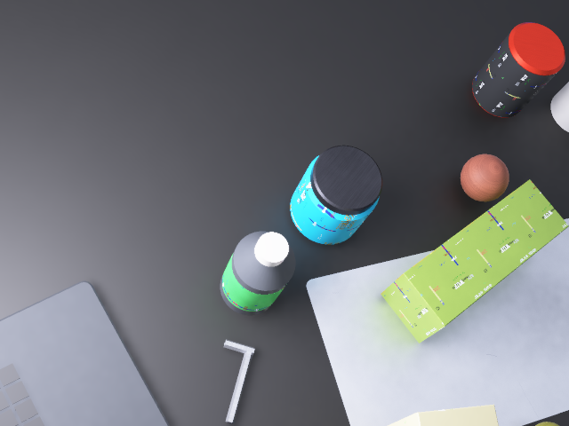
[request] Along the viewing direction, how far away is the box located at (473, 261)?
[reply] About 86.1 cm
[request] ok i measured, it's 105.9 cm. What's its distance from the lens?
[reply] 105.9 cm
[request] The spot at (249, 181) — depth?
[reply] About 113.3 cm
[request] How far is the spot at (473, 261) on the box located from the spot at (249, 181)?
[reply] About 32.3 cm
